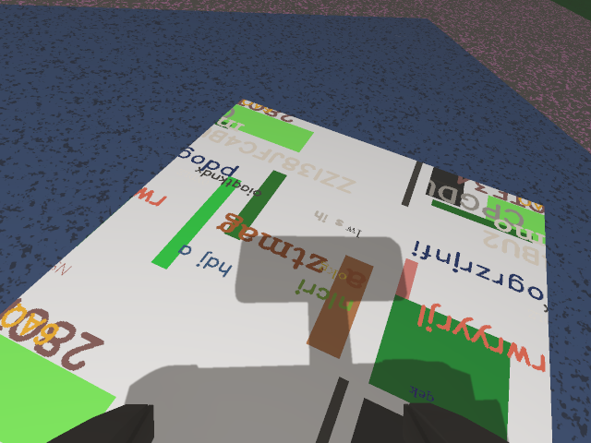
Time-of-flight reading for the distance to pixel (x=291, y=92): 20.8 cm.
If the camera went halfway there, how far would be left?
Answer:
That comes to 10.4 cm.
